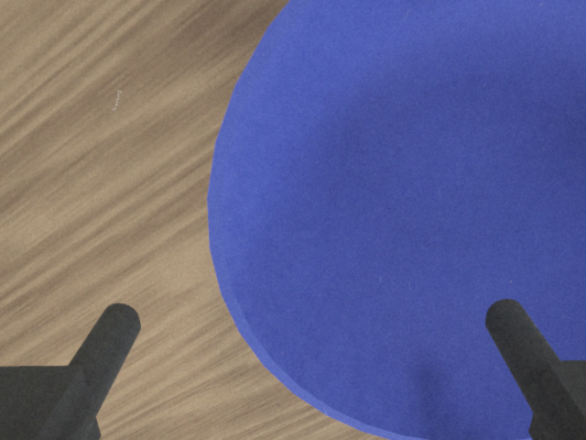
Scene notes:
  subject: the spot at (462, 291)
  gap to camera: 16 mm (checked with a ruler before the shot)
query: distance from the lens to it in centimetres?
Roughly 15.6 cm. The 16 mm figure must have the wrong number or unit.
